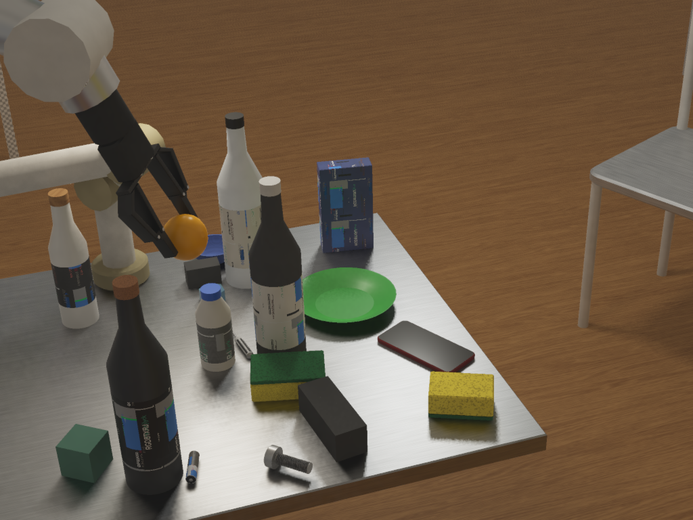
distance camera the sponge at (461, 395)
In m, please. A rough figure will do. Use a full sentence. The sponge at (461, 395) sits 1.5 m from the camera.
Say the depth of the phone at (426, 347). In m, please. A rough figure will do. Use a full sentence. The depth at the phone at (426, 347) is 1.6 m.
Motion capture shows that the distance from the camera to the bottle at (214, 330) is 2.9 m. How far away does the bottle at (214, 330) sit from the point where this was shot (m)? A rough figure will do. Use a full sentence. The bottle at (214, 330) is at a depth of 2.9 m.
